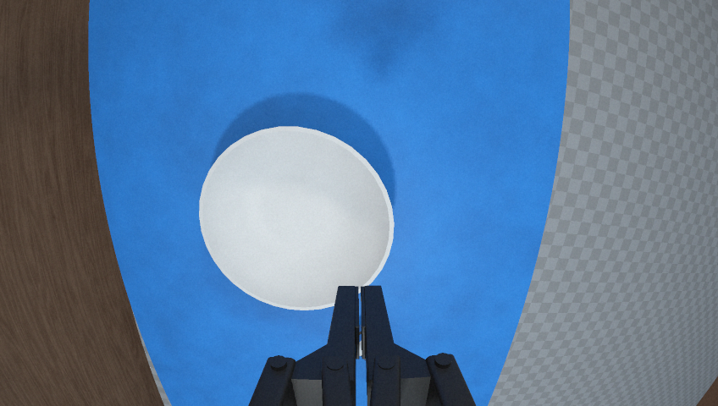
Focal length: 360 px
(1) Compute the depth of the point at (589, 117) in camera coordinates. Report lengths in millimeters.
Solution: Estimated at 240 mm.
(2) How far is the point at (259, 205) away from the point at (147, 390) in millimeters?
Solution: Around 953 mm, point to point.
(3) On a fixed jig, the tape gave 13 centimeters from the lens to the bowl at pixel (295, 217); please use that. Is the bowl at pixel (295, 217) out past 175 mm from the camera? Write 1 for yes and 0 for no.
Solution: 0
